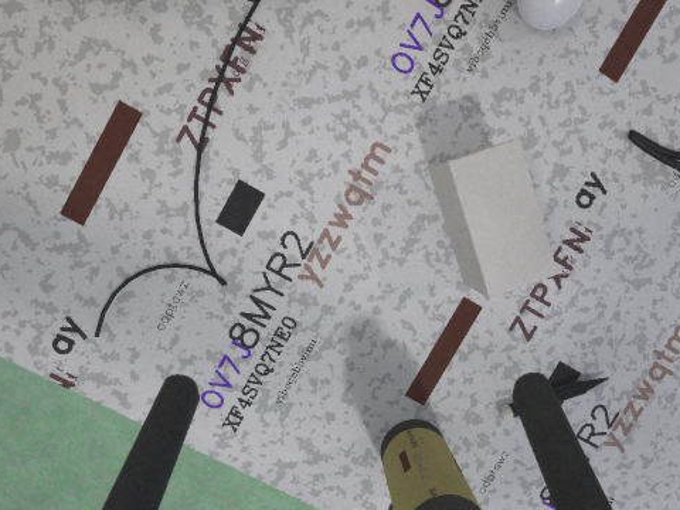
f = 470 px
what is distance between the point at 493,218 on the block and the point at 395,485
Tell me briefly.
They're about 19.1 cm apart.
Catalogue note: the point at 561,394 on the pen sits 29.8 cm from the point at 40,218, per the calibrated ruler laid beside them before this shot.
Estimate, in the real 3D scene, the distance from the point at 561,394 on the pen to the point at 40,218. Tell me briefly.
29.8 cm
